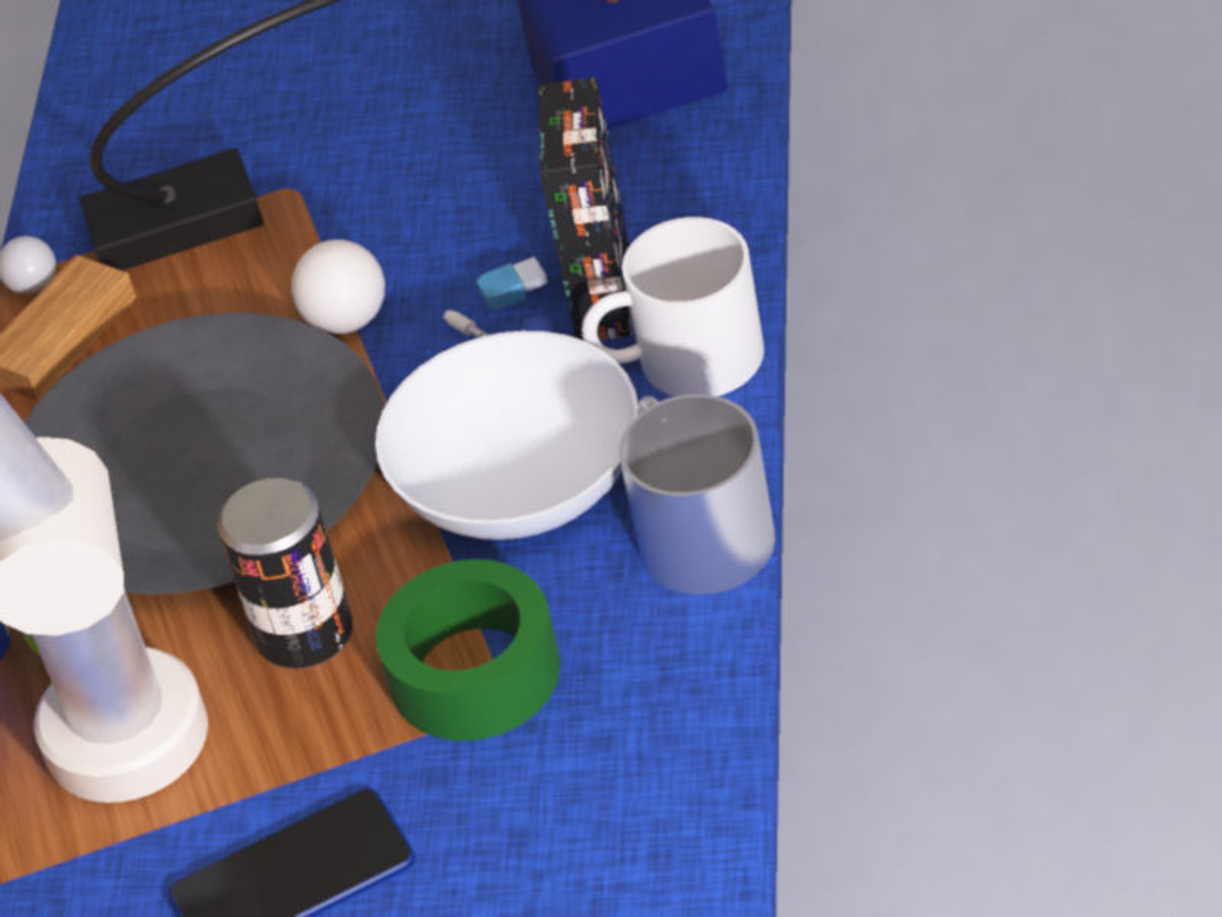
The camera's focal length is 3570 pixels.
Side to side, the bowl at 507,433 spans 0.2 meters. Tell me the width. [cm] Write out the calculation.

Physical size = 20.0 cm (from the question)
No estimate is needed, so the answer is 20.0 cm.
